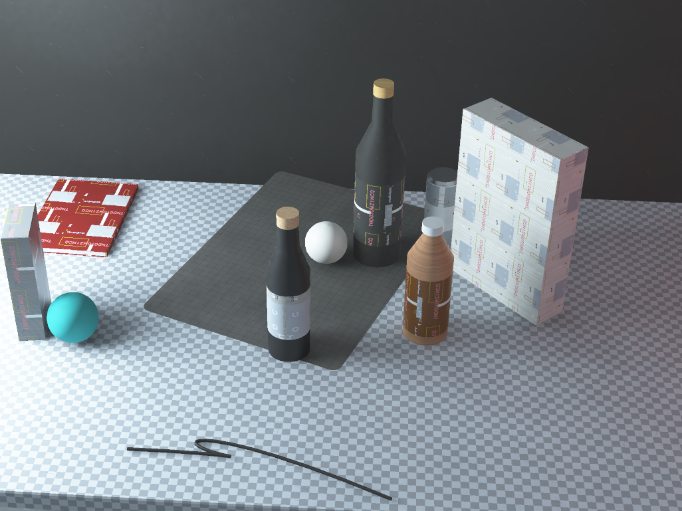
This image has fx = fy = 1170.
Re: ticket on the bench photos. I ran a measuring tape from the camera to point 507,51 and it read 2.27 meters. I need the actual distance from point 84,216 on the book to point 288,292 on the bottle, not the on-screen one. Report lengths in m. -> 0.53 meters
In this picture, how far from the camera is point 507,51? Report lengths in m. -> 2.27 meters
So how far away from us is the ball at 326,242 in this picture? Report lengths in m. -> 1.88 meters
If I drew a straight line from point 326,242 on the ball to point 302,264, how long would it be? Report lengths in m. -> 0.24 meters
